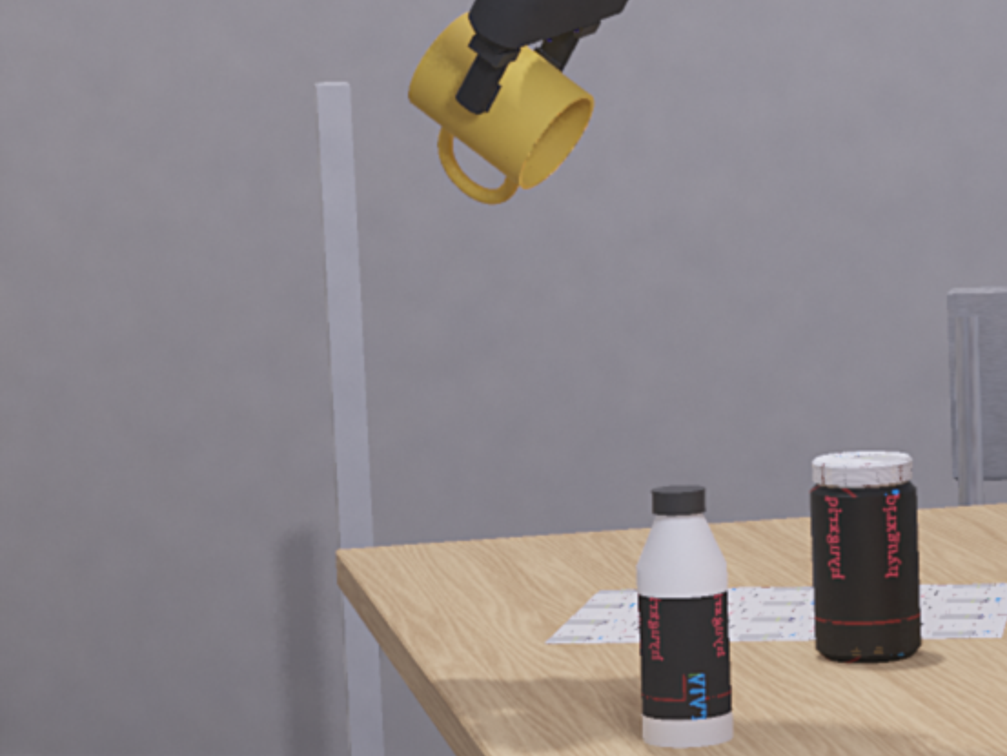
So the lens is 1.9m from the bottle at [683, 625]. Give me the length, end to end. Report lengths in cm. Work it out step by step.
Distance from the camera ≈ 190.0 cm (your figure)
Opposite edges: (677, 485), (688, 745)
Span in the image = √((688 − 677)² + (745 − 485)²) = 260 px
Focal length ≈ 3410 px
Actual span = distance from the camera × span in the image ÷ focal length = 190.0 × 260 ÷ 3410 = 14.5 cm
